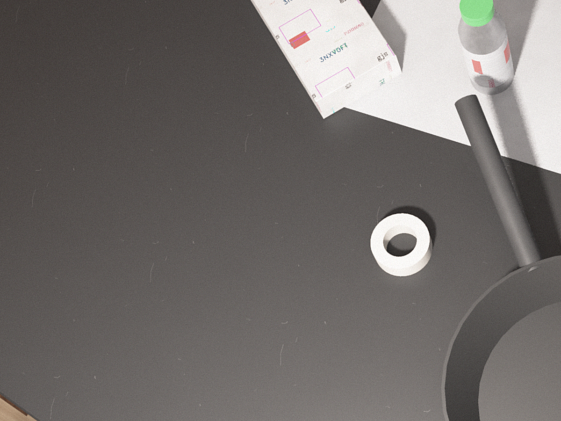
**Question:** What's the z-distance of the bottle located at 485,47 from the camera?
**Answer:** 1.32 meters.

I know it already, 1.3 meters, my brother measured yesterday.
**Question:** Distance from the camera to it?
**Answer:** 1.3 meters.

